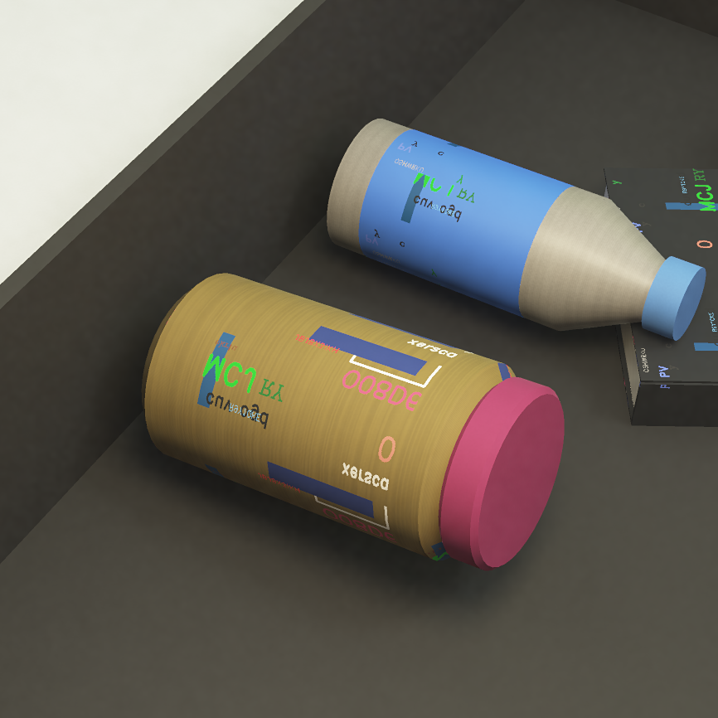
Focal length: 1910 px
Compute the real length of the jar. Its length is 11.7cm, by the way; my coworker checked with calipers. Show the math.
Real size: about 11.7 cm (your figure)
Answer: 11.7 cm
